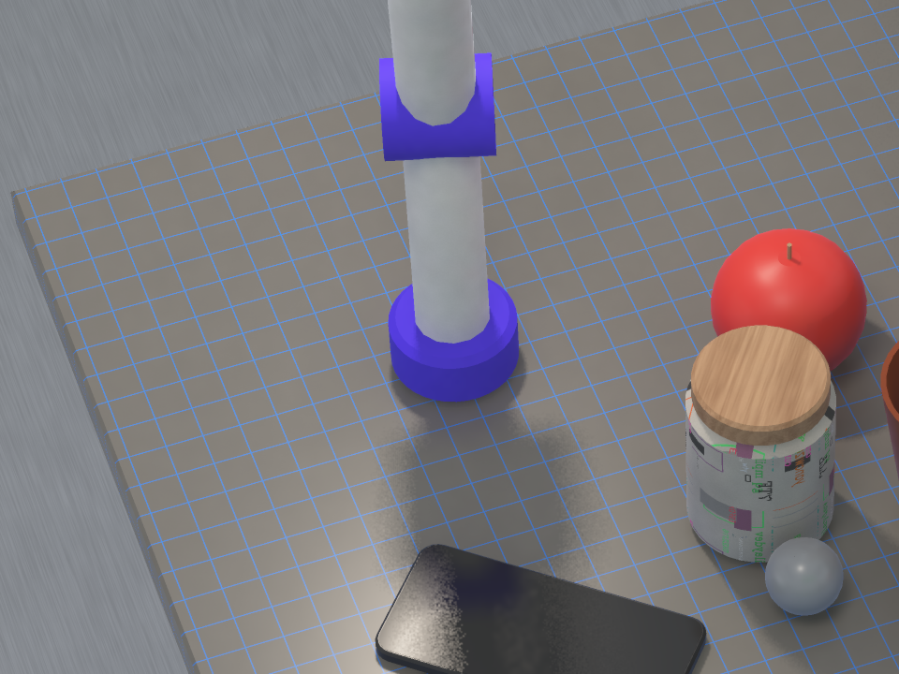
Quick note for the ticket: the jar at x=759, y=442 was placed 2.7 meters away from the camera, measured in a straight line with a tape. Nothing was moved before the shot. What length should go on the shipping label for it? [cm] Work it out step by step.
Distance from the camera = 270.0 cm (your figure)
Edge pixels: (760, 326), (760, 562)
Size in the image = 562 - 326 = 236 px
Focal length ≈ 4810 px
Actual size = distance from the camera × size in the image / focal length = 270.0 × 236 / 4810 = 13.2 cm
